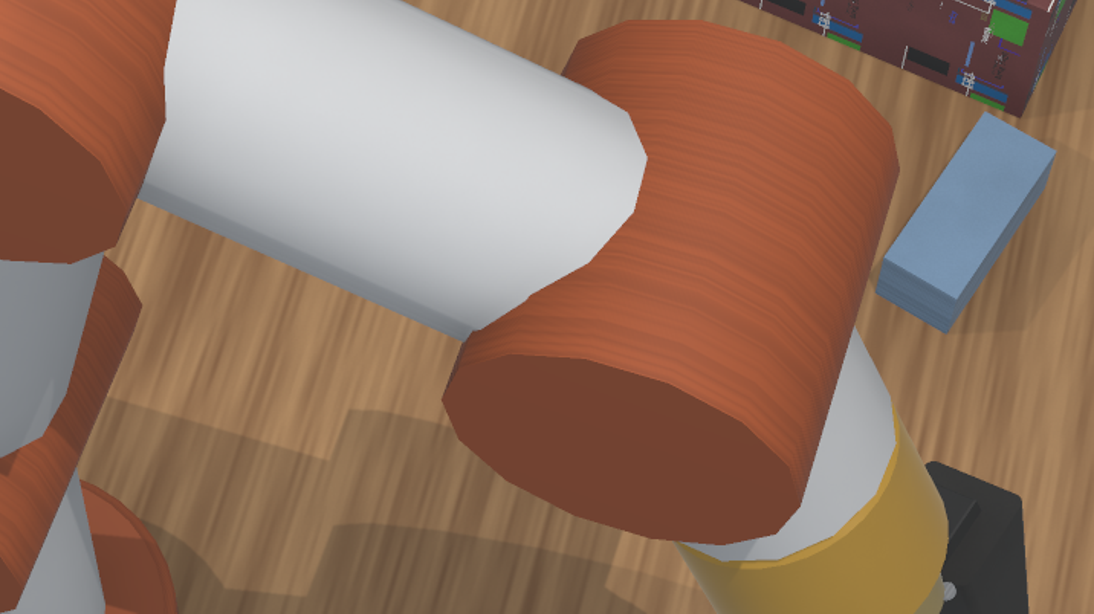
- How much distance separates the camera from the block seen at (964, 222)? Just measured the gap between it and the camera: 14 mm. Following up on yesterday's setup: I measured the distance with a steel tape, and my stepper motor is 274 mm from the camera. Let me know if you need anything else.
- That 14 mm doesn't fit this picture. I'd estimate 1172 mm.
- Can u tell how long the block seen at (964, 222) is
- around 77 mm
